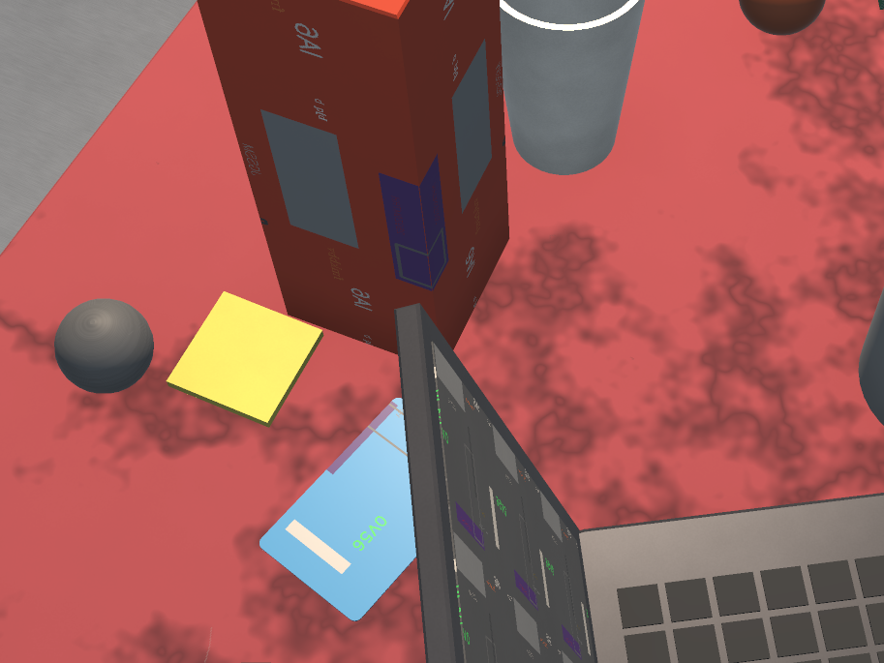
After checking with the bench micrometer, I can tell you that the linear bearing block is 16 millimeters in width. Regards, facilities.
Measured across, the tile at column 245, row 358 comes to 49 millimeters.
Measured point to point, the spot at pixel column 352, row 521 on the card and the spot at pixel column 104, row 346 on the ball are 123 millimeters apart.
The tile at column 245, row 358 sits 669 millimeters from the camera.
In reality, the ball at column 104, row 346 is 39 millimeters wide.
